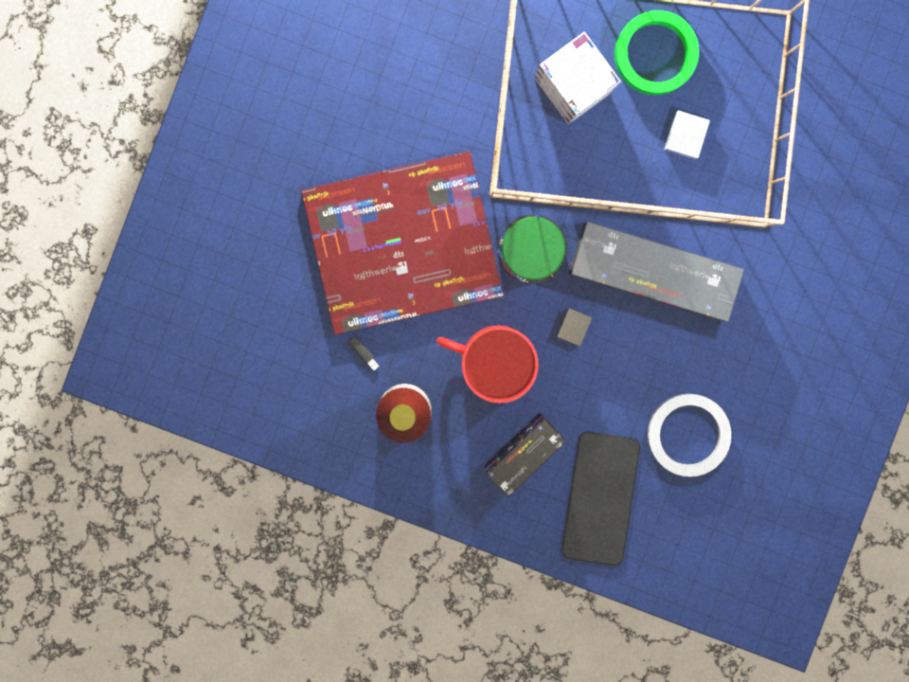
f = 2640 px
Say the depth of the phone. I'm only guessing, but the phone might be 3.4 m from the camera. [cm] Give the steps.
Real size ≈ 16.1 cm
Edge pixels: (591, 562), (610, 434)
Size in the image = √((610 - 591)² + (562 - 434)²) = 129 px
Distance = focal length × real size / size in the image = 2640 × 16.1 / 129 = 329.5 cm
